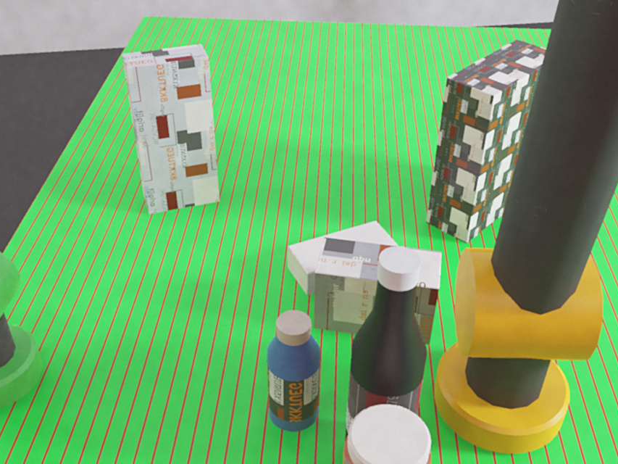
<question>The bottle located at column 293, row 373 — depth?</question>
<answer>634 mm</answer>
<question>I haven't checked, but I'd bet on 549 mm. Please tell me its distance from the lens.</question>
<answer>634 mm</answer>
